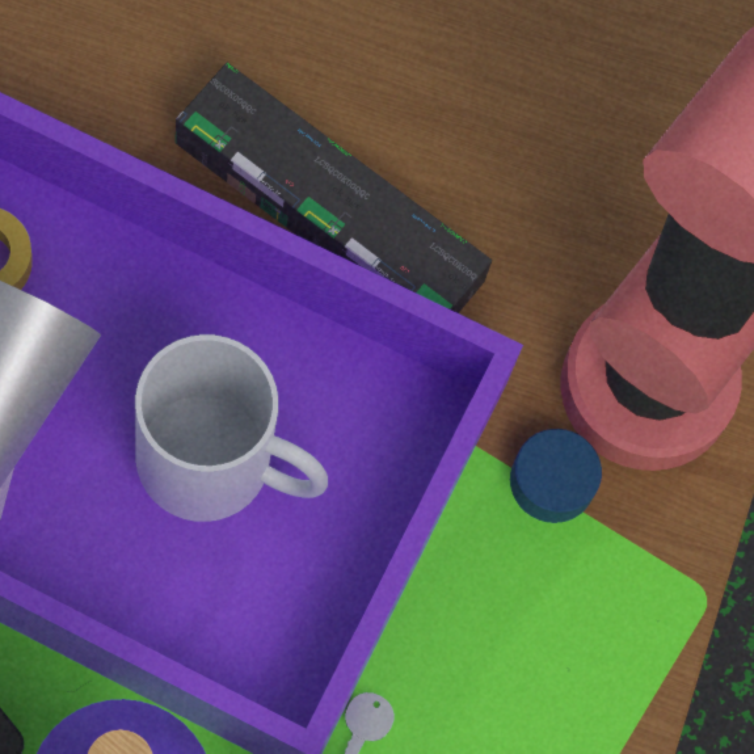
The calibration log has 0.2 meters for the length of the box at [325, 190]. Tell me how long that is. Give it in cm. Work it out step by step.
Physical size = 20.0 cm, as given
Answer: 20.0 cm
